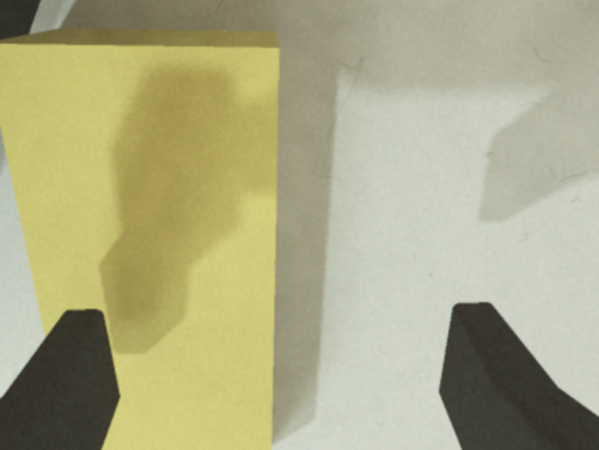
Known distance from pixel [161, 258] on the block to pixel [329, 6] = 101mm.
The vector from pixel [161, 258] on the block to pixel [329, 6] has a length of 101mm.
